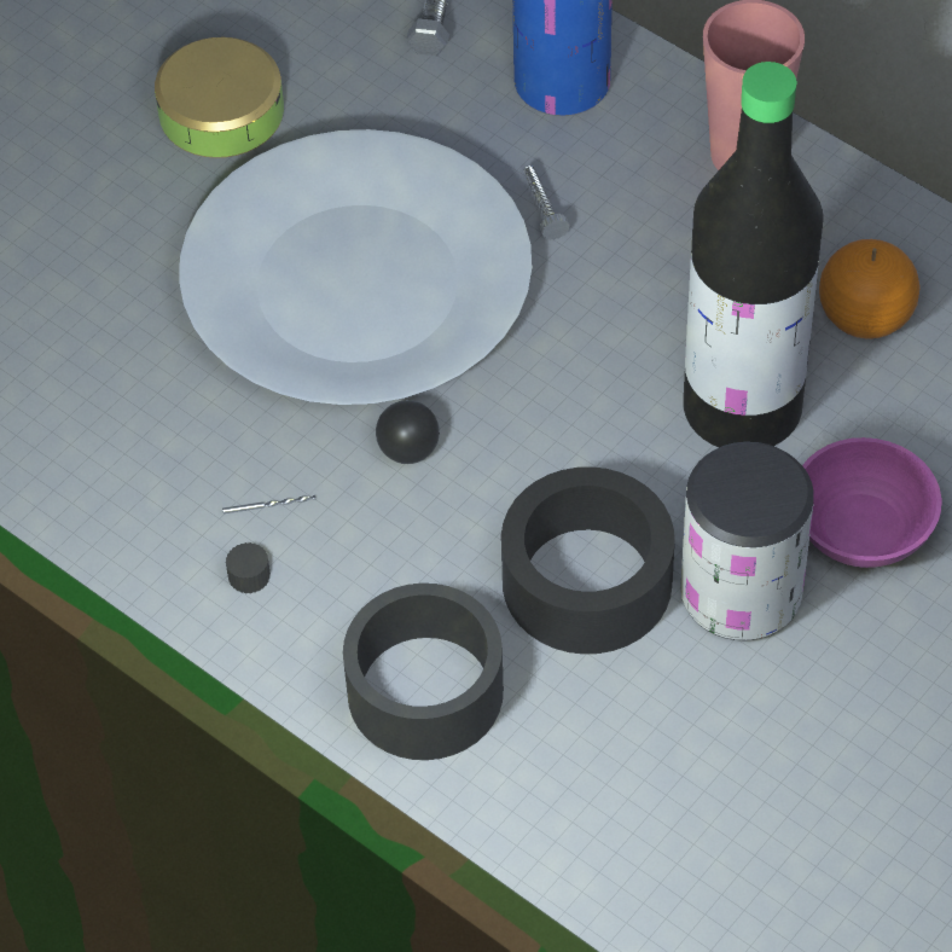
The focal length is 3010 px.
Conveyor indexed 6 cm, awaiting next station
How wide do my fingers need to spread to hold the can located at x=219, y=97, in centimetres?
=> ~8 cm
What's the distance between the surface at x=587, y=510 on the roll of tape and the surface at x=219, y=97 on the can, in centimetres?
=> ~41 cm
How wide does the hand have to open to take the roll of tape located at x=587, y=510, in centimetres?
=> ~10 cm
